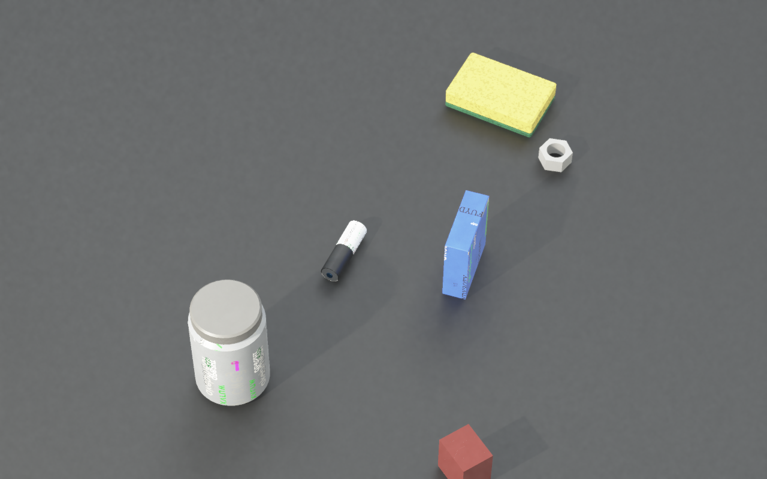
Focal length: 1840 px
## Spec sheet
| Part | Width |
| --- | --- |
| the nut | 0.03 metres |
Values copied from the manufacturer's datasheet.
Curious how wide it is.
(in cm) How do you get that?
True span ≈ 3.0 cm (as stated)
No estimate is needed, so the answer is 3.0 cm.
